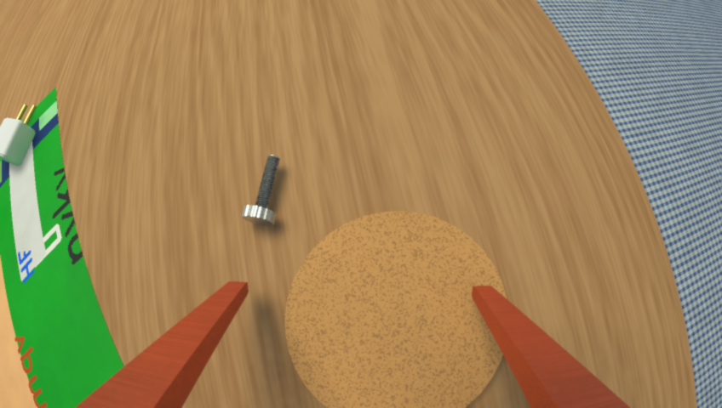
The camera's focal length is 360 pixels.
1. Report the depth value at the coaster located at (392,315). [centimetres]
Around 13.3 centimeters.
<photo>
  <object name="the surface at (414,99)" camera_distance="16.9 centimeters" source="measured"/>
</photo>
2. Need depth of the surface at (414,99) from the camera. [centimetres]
16.9 centimeters, as you mentioned.
